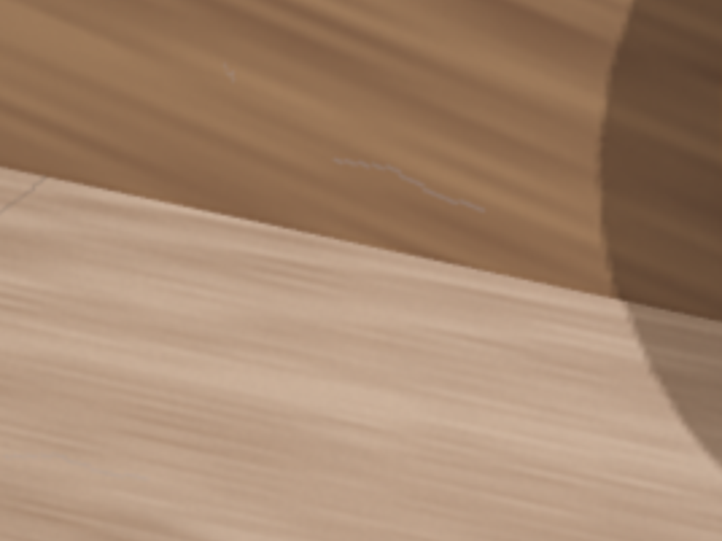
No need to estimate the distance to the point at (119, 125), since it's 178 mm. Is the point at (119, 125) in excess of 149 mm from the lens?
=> yes
